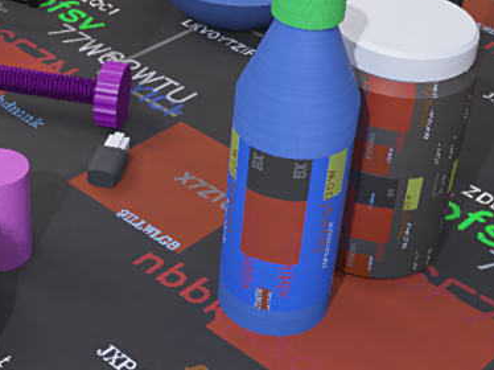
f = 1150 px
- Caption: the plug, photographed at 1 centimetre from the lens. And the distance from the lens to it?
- That 1 centimetre doesn't fit this picture. I'd estimate 62.3 centimetres.
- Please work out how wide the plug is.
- 1.8 centimetres
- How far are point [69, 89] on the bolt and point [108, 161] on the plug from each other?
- 6.4 centimetres
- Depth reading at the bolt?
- 66.5 centimetres
